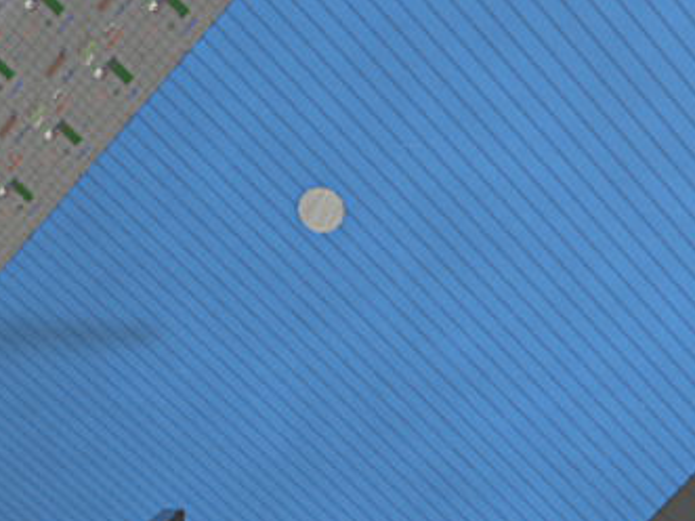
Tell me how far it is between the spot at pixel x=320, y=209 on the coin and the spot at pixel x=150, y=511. 227 mm.
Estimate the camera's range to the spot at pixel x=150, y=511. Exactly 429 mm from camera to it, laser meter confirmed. 429 mm.
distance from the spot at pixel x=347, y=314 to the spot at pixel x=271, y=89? 120 mm.
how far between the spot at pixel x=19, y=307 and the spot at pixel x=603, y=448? 334 mm.
